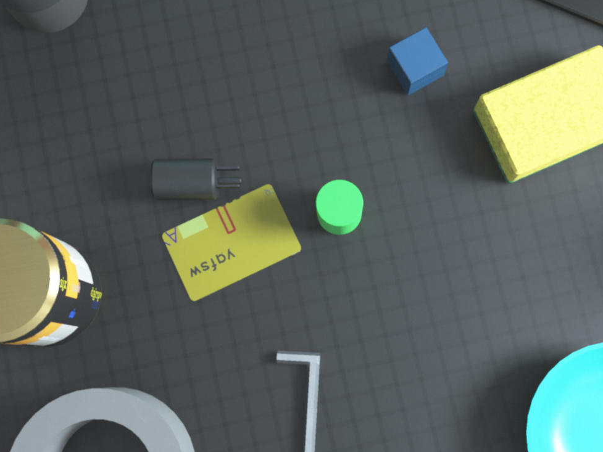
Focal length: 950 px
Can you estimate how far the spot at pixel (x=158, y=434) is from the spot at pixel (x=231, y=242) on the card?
14.4 centimeters
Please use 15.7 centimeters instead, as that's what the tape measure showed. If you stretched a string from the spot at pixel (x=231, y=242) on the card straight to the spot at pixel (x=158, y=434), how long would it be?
15.7 centimeters
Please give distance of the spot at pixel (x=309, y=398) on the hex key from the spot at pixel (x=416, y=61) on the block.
26.8 centimeters
